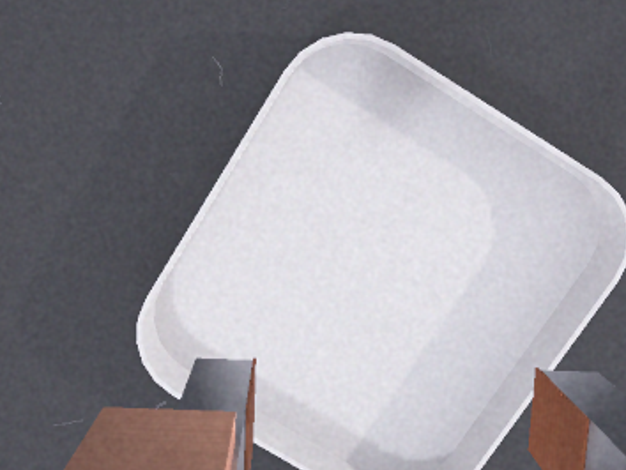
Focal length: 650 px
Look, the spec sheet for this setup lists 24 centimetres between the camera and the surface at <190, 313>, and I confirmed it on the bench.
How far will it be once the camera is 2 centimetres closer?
22 centimetres
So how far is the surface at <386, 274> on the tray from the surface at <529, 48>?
~9.3 centimetres
